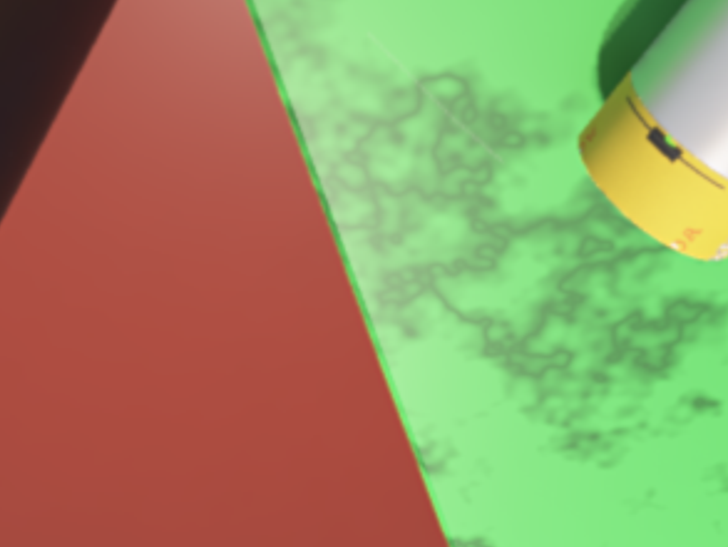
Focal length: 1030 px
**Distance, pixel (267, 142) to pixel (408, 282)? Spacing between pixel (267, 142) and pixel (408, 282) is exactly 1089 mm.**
Straight line: 1089 mm.

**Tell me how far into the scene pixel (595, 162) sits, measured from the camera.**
The camera is 172 mm from pixel (595, 162).

